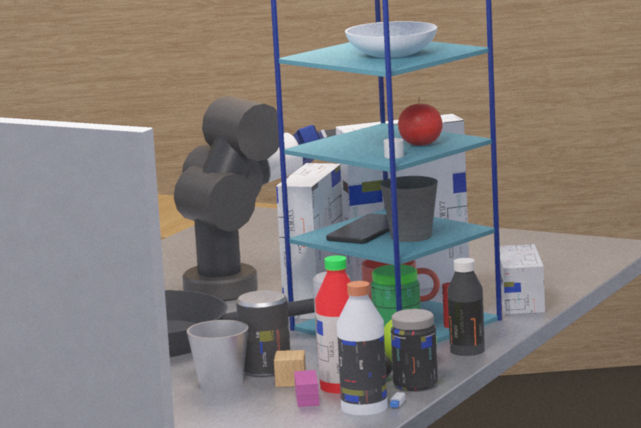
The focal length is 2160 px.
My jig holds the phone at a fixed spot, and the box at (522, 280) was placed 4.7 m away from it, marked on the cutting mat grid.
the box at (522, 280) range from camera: 4.7 m
